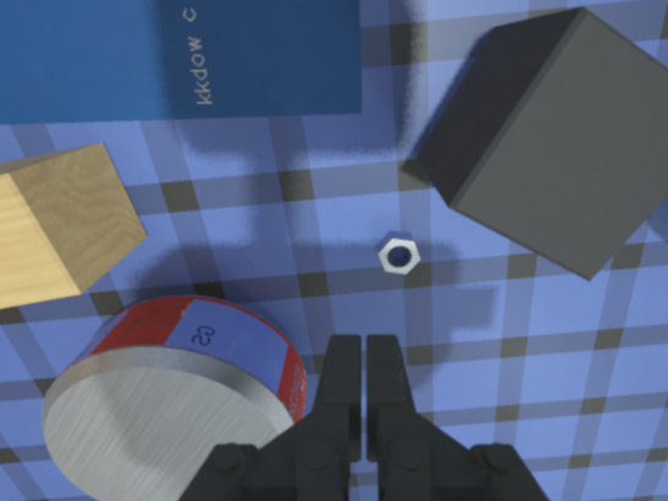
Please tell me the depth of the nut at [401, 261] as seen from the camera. about 0.132 metres
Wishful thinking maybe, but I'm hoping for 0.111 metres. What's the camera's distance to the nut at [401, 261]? about 0.132 metres
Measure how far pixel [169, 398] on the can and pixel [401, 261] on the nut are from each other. about 0.086 metres
